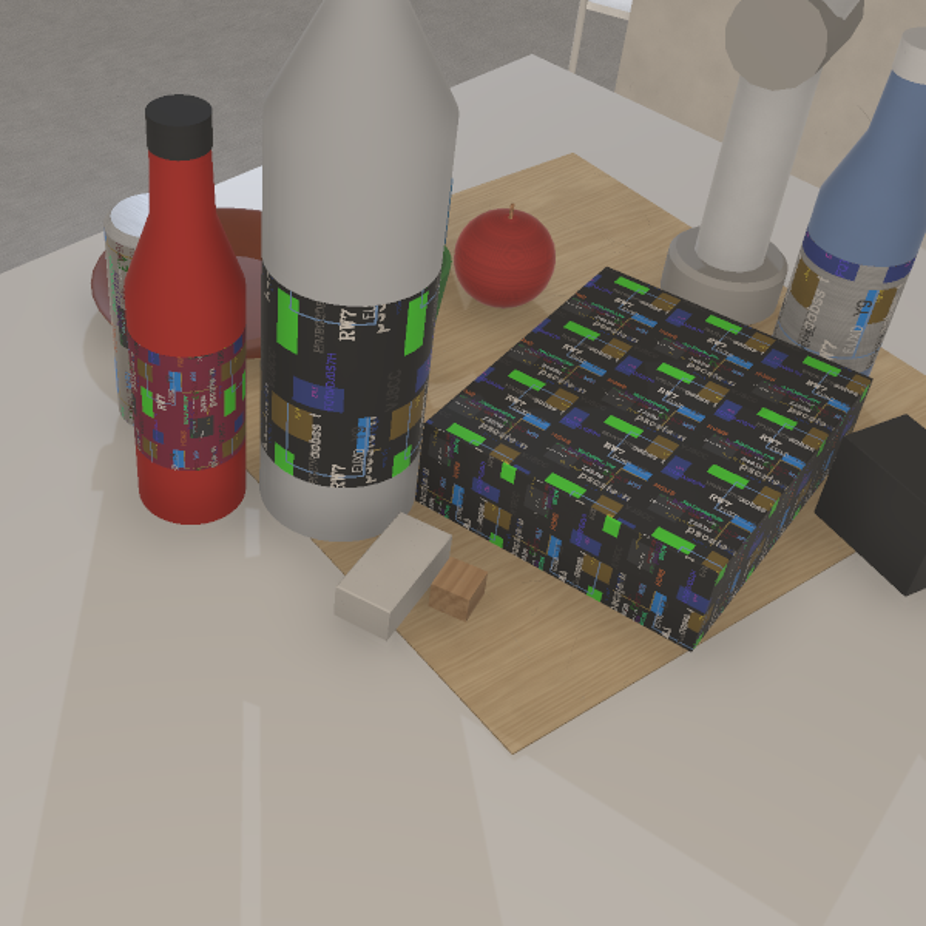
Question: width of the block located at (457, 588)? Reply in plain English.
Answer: It's about 2.5cm across.

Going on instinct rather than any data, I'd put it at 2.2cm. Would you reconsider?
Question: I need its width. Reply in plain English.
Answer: Around 2.5cm across.

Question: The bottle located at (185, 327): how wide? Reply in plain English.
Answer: My estimate is 5.8cm.

